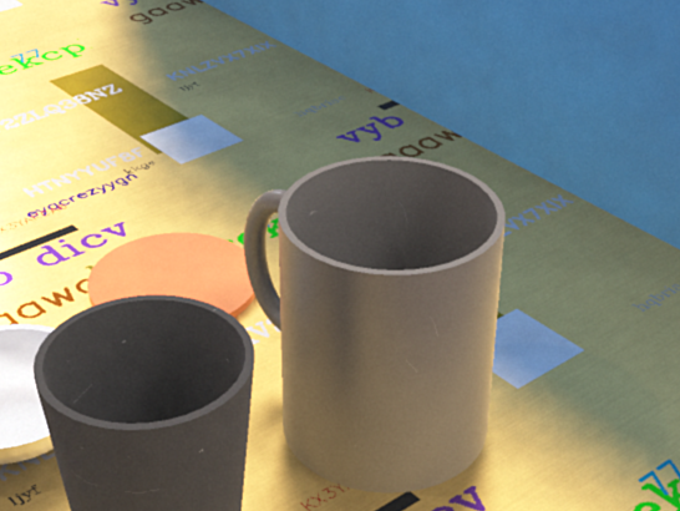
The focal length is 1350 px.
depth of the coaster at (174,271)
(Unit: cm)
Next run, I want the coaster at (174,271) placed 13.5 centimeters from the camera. About 67.8 centimeters
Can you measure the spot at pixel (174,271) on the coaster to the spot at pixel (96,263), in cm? About 4.1 centimeters
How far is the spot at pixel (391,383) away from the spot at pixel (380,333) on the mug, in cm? About 2.4 centimeters
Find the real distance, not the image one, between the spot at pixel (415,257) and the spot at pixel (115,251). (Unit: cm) About 18.2 centimeters
